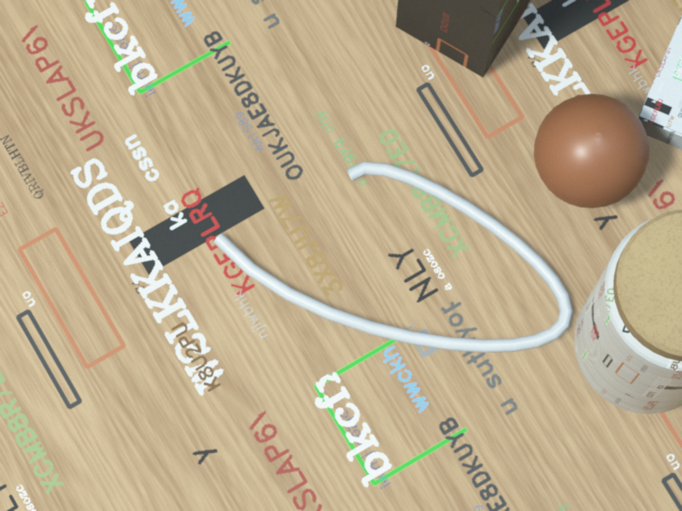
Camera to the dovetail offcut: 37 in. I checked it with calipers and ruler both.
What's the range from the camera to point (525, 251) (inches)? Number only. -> 42.9
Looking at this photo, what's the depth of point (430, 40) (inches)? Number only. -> 43.7
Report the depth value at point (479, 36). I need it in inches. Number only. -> 41.8
